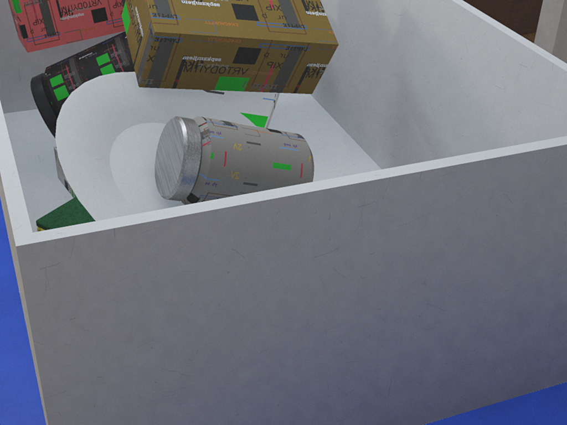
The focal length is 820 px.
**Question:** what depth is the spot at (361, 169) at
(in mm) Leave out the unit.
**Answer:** 890

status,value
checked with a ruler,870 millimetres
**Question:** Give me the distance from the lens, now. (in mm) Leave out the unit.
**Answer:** 870

